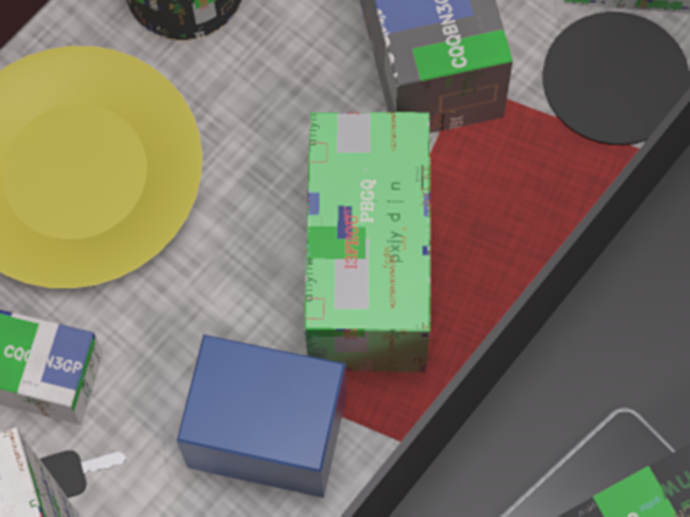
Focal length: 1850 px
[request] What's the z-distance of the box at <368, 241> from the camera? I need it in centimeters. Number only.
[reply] 99
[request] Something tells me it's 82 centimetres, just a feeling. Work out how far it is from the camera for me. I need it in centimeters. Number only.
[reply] 99
